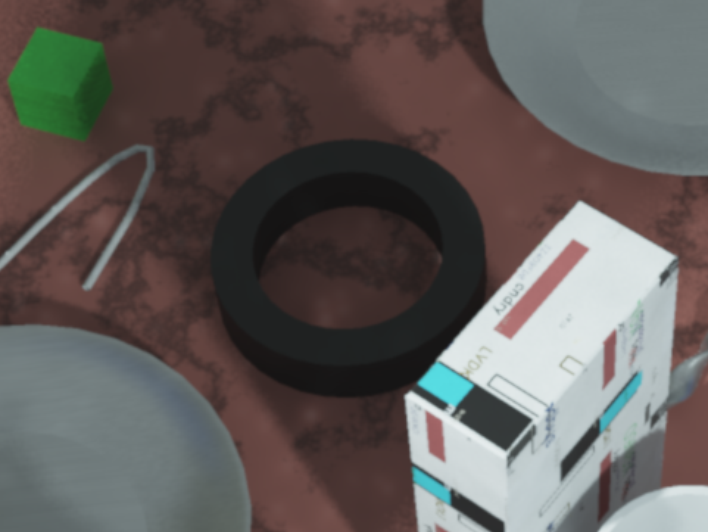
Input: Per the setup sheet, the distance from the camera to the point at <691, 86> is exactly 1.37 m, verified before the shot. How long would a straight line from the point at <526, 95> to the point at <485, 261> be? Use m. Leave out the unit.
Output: 0.116
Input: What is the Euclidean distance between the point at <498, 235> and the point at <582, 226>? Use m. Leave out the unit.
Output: 0.293
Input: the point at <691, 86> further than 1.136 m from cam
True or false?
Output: true
